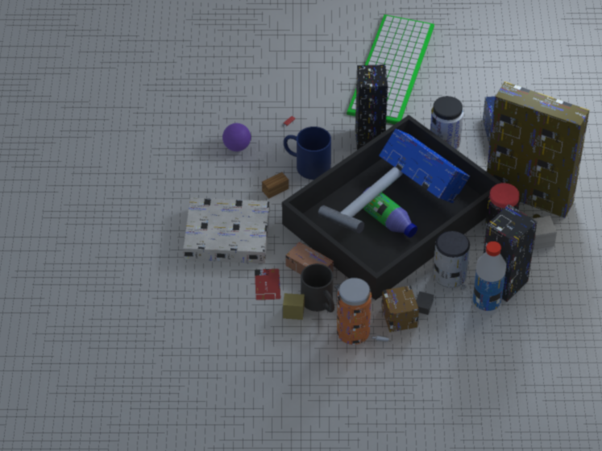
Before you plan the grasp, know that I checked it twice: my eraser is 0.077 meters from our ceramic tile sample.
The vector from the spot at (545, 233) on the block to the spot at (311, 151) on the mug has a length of 0.56 meters.
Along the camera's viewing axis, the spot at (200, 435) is 3.54 meters out.
